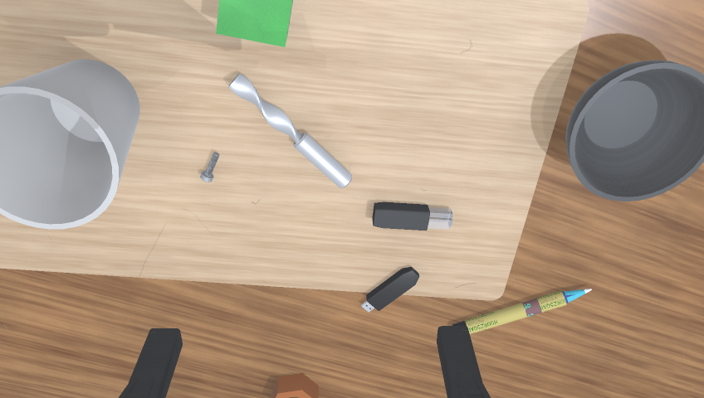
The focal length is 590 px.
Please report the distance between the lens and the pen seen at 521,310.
16.4 inches.
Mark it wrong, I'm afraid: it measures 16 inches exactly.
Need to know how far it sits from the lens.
16 inches.
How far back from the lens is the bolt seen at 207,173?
13.7 inches.
